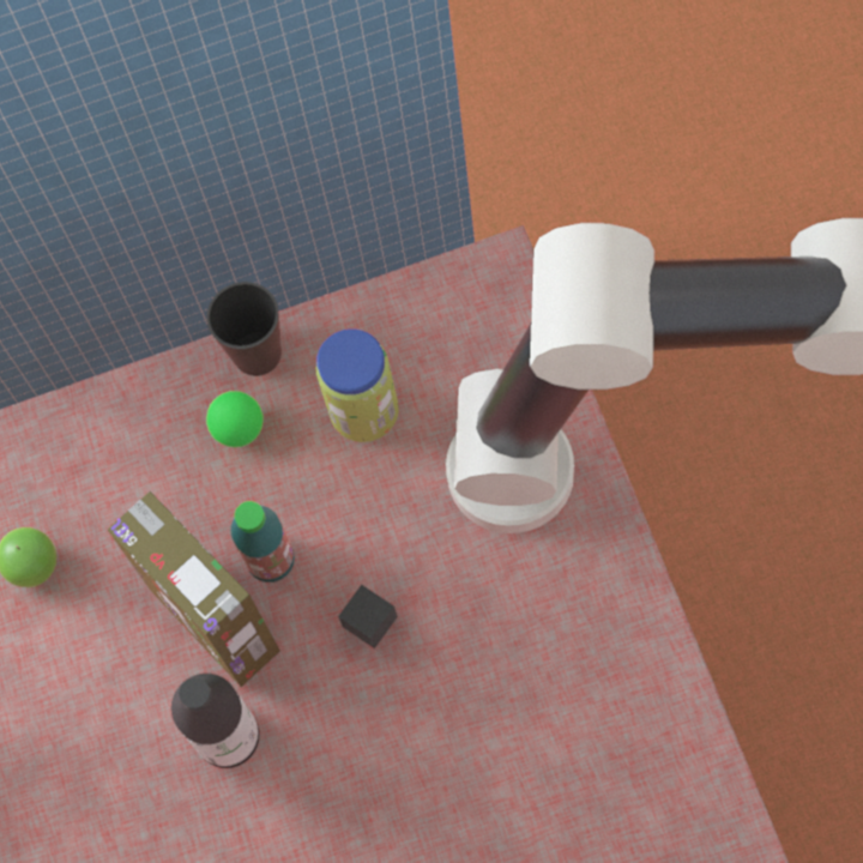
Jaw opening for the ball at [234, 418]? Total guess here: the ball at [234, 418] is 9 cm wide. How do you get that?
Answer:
Distance from the camera ~ 218.7 cm
Opposite edges: (206, 418), (261, 418)
Size in the image = 261 - 206 = 55 px
Focal length ~ 2000 px
True size = distance from the camera * size in the image / focal length = 218.7 * 55 / 2000 = 6.0 cm
